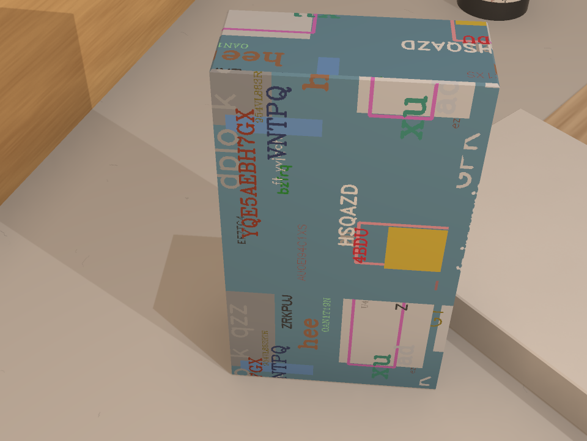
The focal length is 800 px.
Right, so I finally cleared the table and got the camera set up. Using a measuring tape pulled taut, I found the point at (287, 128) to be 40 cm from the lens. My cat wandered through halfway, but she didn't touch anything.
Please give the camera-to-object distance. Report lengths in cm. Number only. 40
